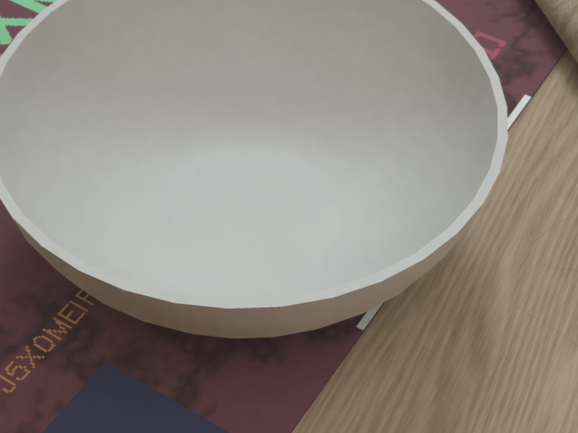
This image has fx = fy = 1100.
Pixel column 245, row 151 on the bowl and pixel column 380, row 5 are 71 millimeters apart.
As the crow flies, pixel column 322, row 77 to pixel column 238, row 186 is 53 millimeters.
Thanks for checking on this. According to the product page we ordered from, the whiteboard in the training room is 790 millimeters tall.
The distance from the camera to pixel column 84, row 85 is 382 millimeters.
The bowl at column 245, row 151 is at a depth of 397 millimeters.
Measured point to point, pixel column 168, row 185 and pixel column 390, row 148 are 79 millimeters apart.
